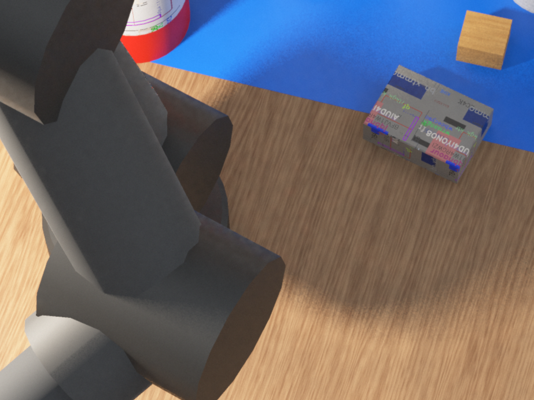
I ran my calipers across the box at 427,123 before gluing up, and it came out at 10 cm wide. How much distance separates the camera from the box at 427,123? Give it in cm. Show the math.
True span ≈ 10.0 cm, as given
Edge pixels: (378, 99), (477, 147)
Apparent span = √((477 − 378)² + (147 − 99)²) = 110 px
Focal length ≈ 2270 px
Distance from the camera = focal length × true span / apparent span = 2270 × 10.0 / 110 = 206.4 cm
